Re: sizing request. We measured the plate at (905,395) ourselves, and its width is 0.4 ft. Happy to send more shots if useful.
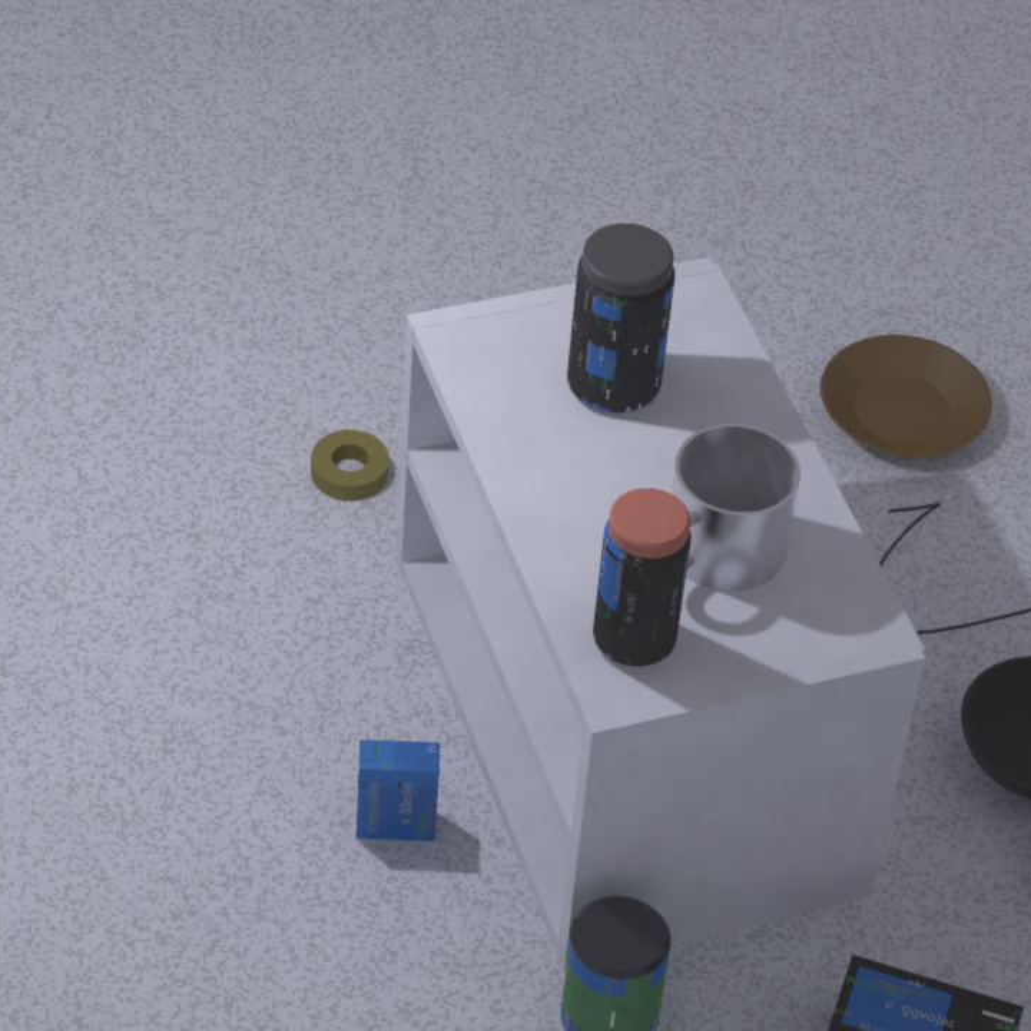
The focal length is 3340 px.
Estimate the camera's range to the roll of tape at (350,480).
The depth is 7.6 ft.
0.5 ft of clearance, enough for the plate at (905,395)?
yes
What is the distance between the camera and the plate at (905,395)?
The camera is 7.9 ft from the plate at (905,395).
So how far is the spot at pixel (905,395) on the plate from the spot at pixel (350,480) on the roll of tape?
Straight line: 1.4 ft.
